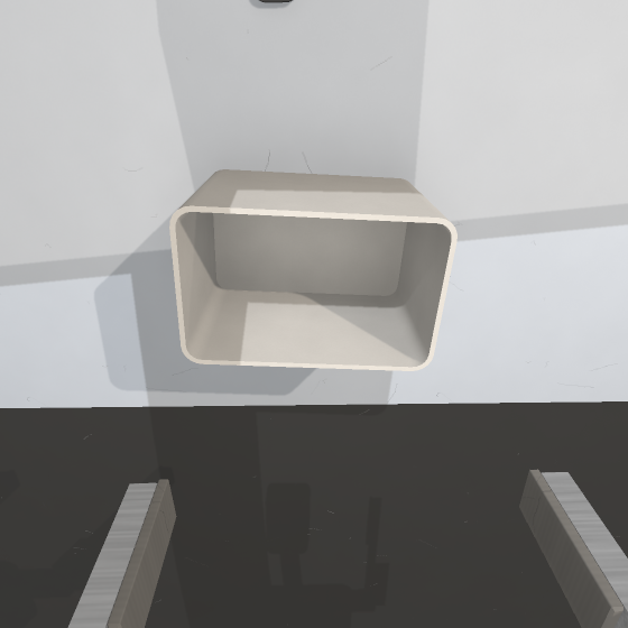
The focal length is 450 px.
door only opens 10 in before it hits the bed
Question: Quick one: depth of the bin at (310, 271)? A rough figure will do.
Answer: 11 in

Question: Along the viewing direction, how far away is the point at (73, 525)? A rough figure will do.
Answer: 15 in

